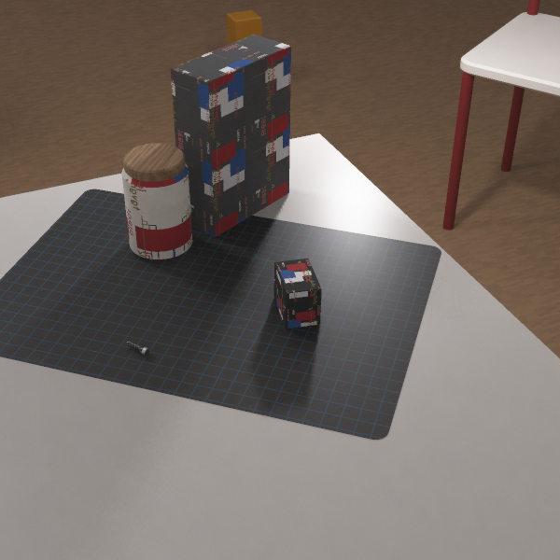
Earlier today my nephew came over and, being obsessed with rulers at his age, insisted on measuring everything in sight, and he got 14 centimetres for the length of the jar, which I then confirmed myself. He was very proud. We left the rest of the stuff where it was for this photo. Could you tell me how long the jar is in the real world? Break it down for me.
Real size = 14.0 cm, as given
Answer: 14.0 cm
